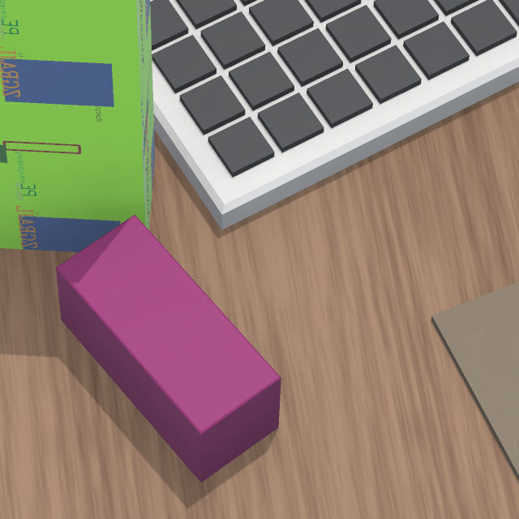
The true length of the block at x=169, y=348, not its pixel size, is 8.2 cm.
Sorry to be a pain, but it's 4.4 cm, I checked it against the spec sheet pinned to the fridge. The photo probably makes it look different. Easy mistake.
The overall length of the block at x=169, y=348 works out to 4.4 cm.
